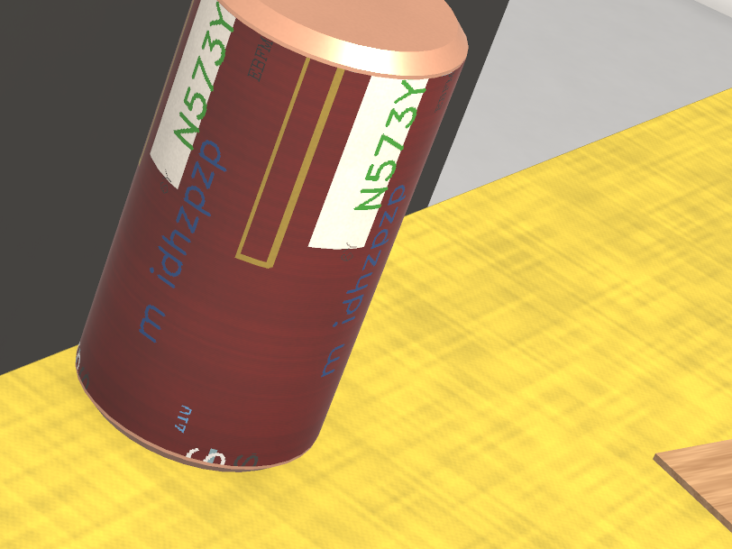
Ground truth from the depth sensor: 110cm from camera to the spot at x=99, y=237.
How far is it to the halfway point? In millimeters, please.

550

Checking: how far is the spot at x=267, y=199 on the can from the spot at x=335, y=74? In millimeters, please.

36

